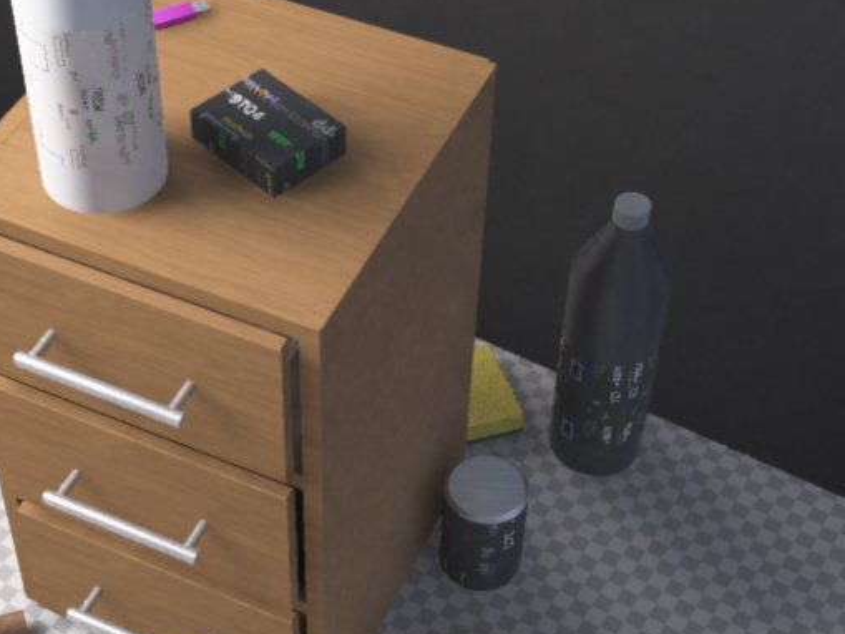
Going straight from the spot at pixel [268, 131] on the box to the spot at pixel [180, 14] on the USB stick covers 0.18 metres.
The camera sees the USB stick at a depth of 1.33 metres.
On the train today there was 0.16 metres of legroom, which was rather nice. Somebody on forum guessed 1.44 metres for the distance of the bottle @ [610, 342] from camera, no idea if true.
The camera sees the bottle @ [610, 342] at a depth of 1.52 metres.
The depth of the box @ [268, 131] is 1.21 metres.
